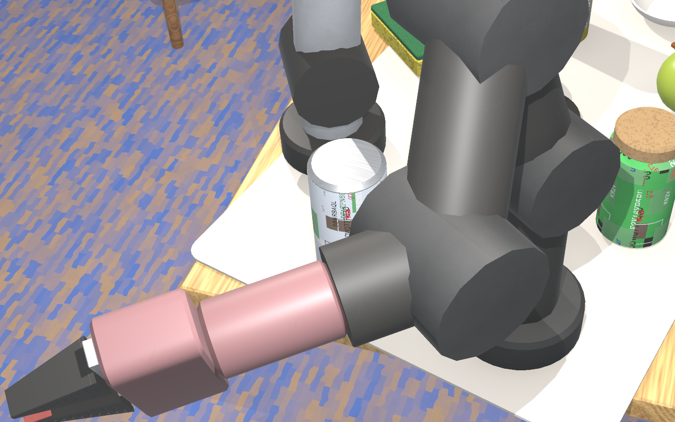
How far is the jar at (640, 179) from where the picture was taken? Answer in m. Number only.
0.853
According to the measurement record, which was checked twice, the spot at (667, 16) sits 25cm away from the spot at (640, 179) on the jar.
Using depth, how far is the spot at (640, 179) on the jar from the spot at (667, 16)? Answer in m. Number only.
0.25
